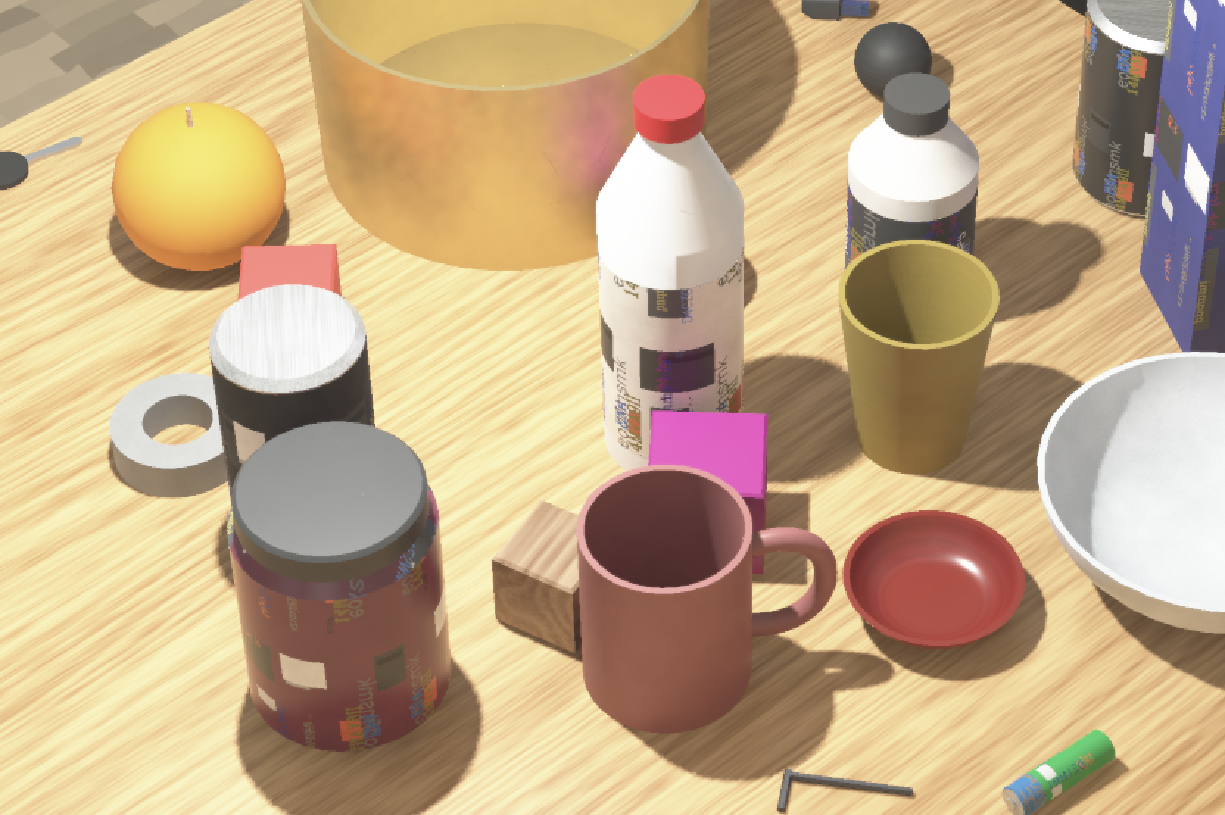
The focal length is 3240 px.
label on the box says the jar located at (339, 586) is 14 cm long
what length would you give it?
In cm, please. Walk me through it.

Physical span = 14.0 cm (as stated)
So the length is 14.0 cm.
